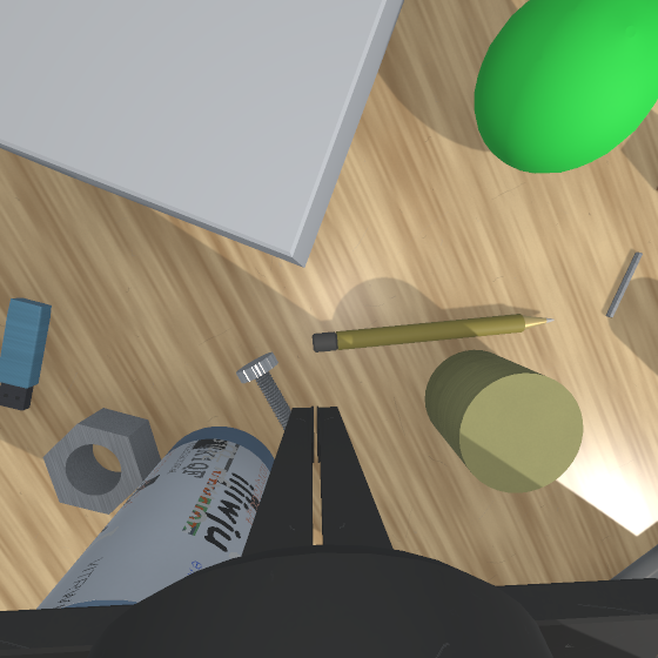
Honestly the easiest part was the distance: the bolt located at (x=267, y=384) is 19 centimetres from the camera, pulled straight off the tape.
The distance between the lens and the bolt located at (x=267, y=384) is 19 centimetres.
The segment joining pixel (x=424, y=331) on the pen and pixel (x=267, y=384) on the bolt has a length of 8.5 centimetres.
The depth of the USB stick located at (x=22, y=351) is 18.8 centimetres.
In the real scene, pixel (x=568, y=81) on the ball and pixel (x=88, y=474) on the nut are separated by 27.3 centimetres, point to point.
